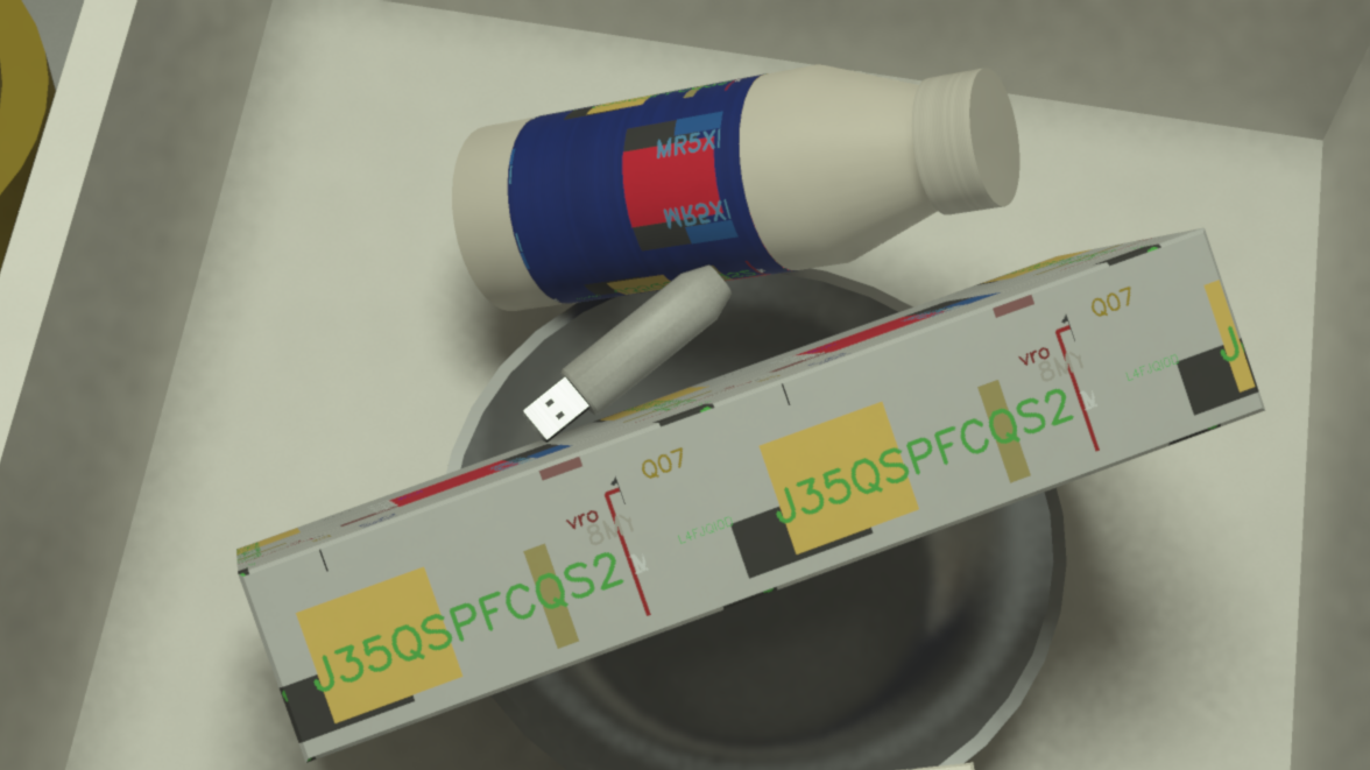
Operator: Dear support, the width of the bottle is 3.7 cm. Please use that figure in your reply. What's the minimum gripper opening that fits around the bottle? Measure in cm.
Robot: 3.7 cm
